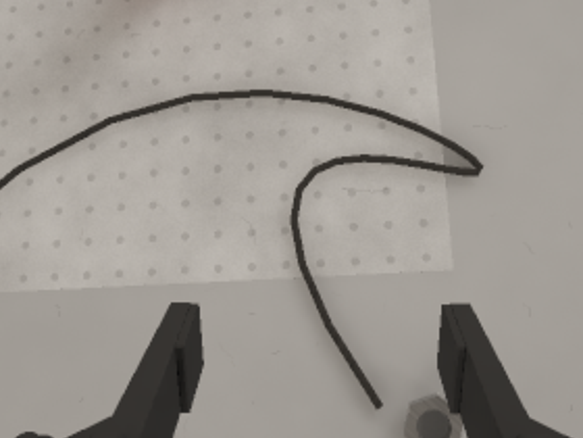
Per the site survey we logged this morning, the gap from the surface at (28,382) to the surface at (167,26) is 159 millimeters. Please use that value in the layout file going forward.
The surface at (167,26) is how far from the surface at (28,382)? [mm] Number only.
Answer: 159
